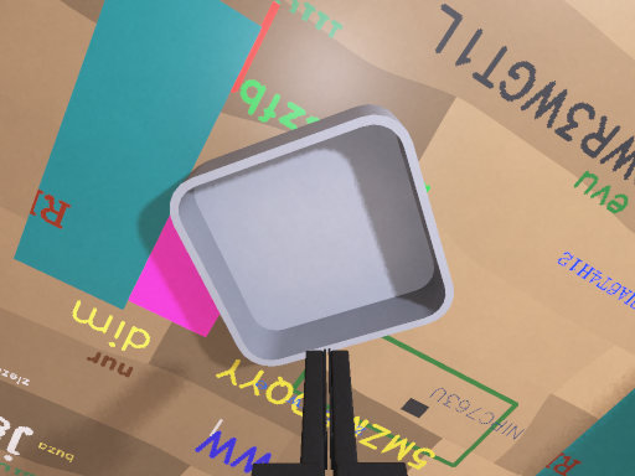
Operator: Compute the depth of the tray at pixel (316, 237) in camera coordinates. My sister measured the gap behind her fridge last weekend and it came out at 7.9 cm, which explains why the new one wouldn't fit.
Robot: around 23.2 cm
